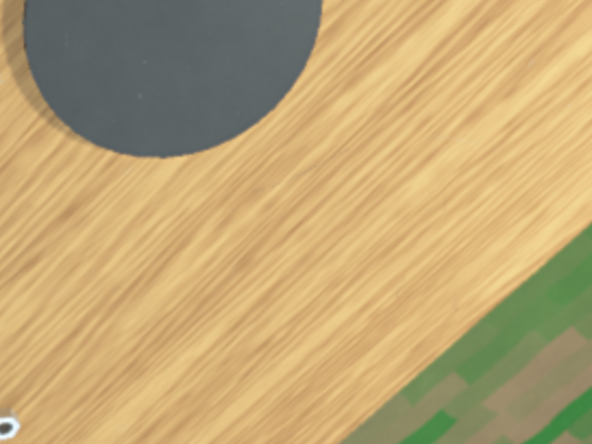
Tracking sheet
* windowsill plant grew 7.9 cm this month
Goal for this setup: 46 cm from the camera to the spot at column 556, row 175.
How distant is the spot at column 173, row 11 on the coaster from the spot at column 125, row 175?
approx. 5.8 cm
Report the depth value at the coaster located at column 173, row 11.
approx. 28.8 cm
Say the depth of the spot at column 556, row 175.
approx. 39 cm
